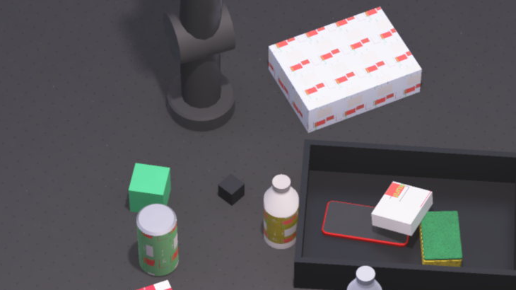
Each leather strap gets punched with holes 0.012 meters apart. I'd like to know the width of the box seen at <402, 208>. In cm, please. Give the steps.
Depth ~ 400.1 cm
Edges: (379, 202), (425, 214)
Size in pixels = sqrt((425 - 379)**2 + (214 - 202)**2) = 48 px
Focal length ~ 2370 px
Real size = depth * size in pixels / focal length = 400.1 * 48 / 2370 = 8.1 cm
